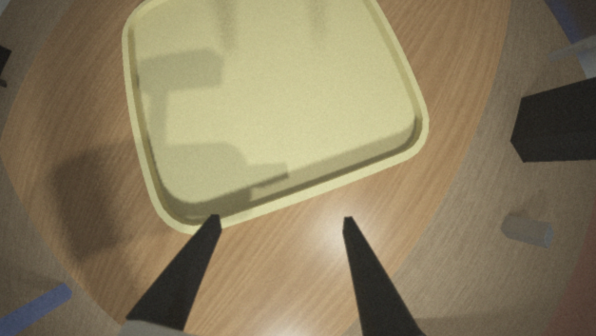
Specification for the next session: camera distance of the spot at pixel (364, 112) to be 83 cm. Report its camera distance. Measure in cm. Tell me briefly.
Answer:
It's 20 centimeters away.
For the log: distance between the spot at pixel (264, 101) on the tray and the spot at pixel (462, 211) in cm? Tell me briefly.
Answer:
I get 153.1 centimeters.
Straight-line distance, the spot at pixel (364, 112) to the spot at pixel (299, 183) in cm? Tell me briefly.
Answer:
approx 8.4 centimeters
